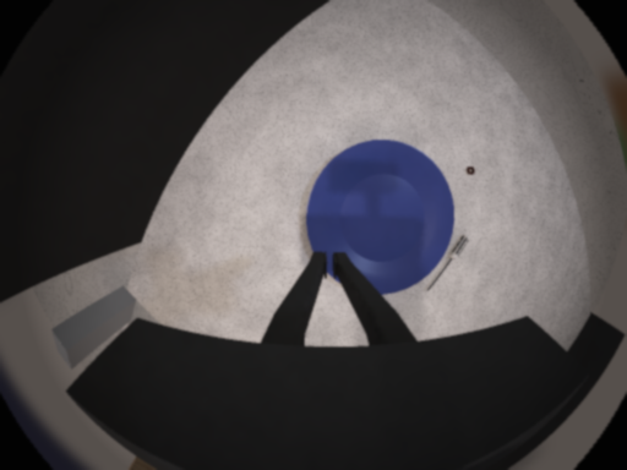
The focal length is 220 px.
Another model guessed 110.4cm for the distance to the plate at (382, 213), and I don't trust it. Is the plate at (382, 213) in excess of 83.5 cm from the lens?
No.

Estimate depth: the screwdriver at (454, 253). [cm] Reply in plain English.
The range from the camera to the screwdriver at (454, 253) is 35.7 cm.

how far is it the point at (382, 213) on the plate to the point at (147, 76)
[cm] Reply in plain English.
The segment joining the point at (382, 213) on the plate and the point at (147, 76) has a length of 50.9 cm.

